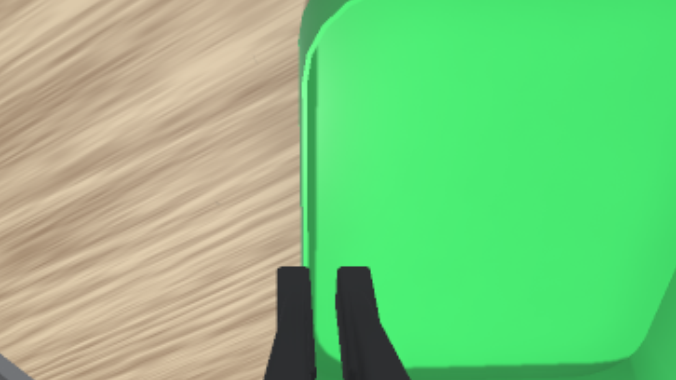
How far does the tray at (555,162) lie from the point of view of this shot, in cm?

32 cm

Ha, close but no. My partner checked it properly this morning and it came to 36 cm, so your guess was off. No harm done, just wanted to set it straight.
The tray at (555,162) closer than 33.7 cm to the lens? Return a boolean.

false

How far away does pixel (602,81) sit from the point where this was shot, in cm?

33 cm

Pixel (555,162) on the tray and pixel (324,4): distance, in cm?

17.4 cm

